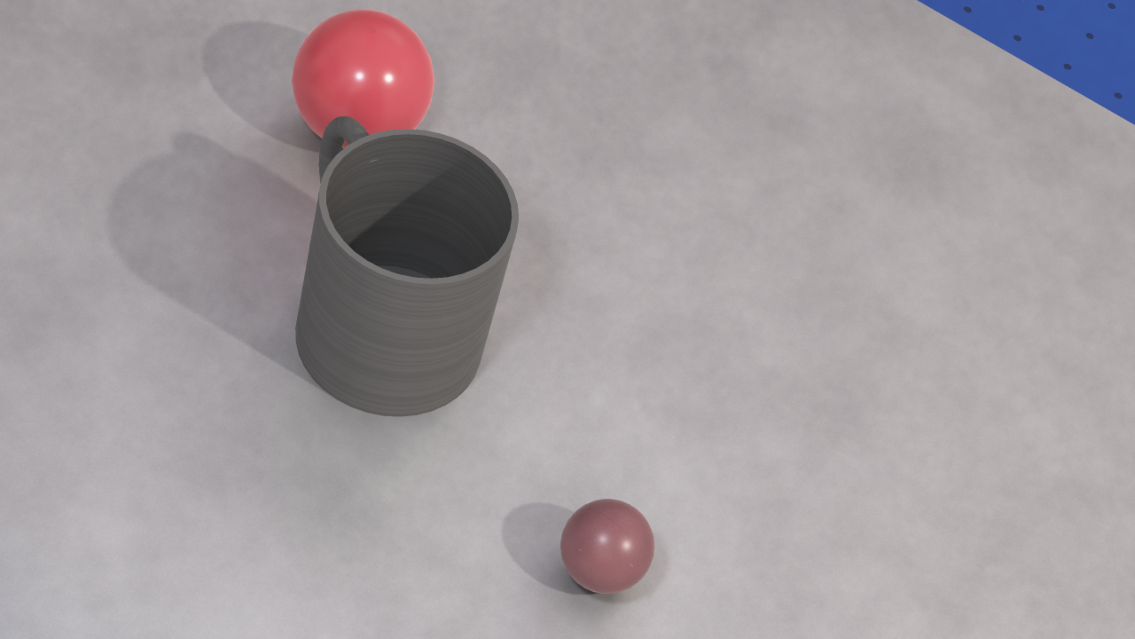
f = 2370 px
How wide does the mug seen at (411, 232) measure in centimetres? 8.2
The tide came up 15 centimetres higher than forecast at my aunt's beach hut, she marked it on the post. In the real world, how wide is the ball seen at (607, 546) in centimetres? 3.9
